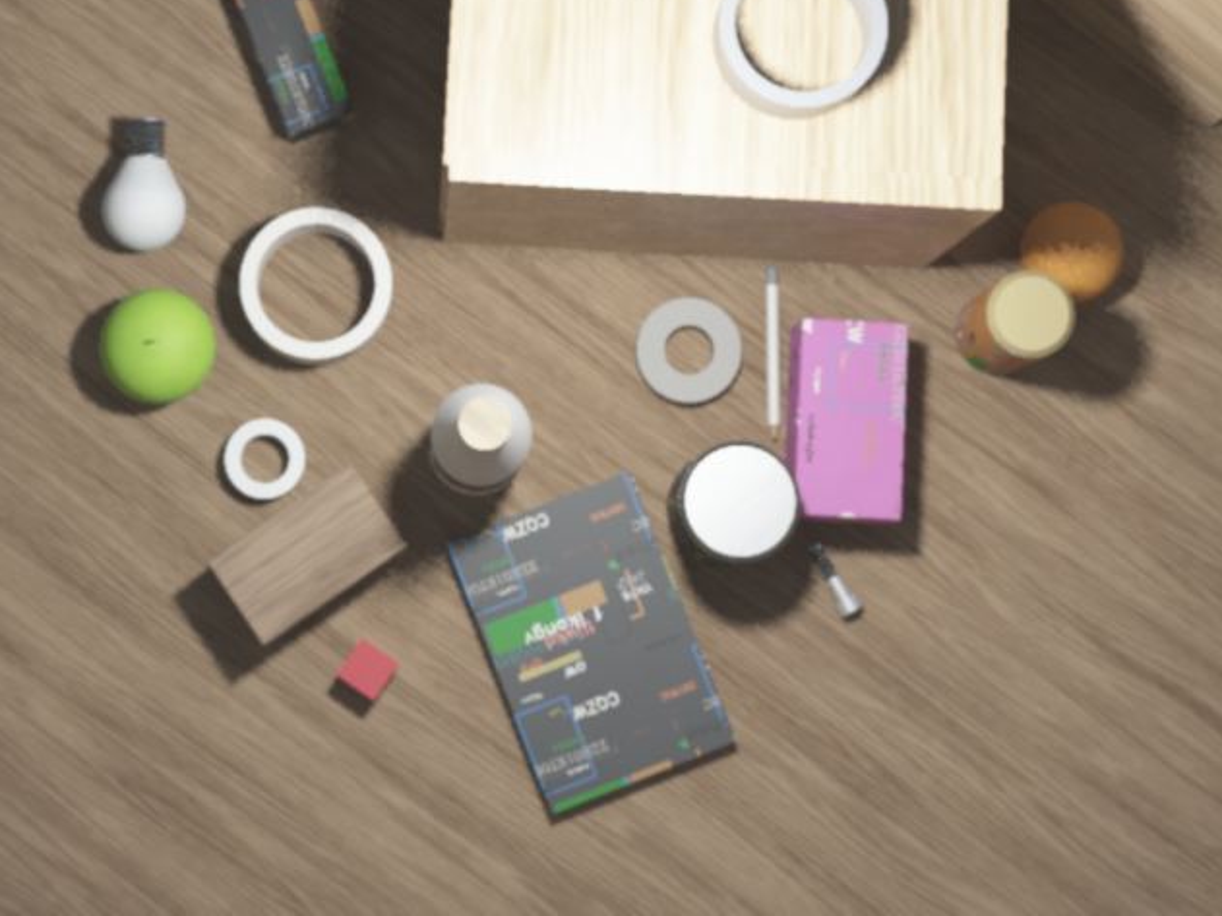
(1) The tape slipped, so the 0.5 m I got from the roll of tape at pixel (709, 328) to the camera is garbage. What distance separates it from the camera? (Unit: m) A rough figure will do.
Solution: Its depth is about 2.2 m.
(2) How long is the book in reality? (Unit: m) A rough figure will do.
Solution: I'd put the book at 0.2 m.
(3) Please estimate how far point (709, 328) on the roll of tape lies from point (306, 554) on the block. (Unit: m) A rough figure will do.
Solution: Just about 0.3 m.
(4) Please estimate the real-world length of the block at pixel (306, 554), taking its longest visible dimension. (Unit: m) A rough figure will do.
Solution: Maybe 0.1 m.
